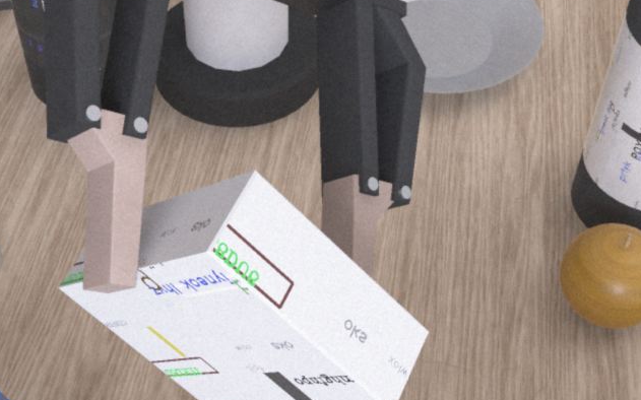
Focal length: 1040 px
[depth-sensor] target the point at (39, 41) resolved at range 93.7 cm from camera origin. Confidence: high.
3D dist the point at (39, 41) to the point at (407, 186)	57.1 cm
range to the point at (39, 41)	93.7 cm
